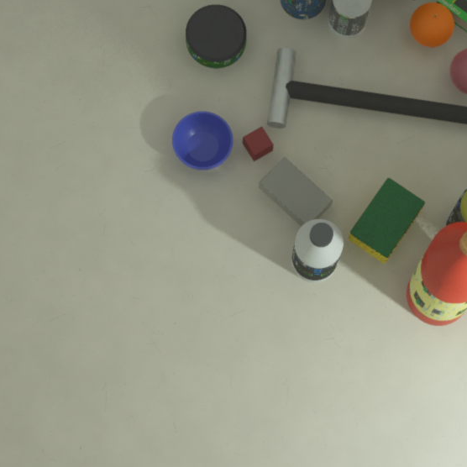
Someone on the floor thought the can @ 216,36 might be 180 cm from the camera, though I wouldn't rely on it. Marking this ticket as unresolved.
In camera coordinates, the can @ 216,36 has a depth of 220 cm.
